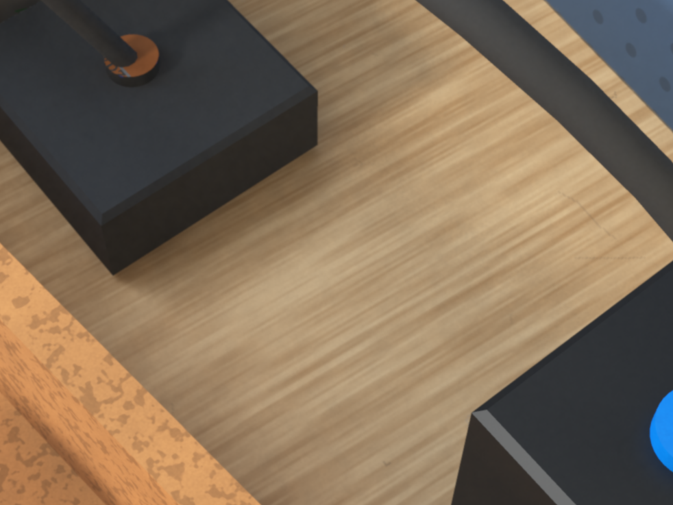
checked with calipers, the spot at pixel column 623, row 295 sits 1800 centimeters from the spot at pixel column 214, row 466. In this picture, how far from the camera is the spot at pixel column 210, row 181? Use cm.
42.9 centimeters
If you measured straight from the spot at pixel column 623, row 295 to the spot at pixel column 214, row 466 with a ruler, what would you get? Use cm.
It looks closer to 16.3 centimeters, so I'd double-check that 1800 centimeters.
